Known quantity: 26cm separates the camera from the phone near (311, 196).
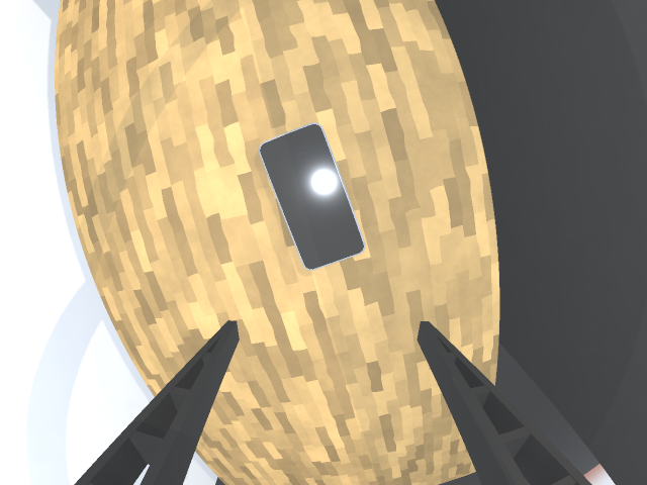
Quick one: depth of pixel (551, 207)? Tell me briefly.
It's 42cm away.
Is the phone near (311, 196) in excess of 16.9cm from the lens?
Yes
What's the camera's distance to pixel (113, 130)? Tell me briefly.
The camera is 25cm from pixel (113, 130).
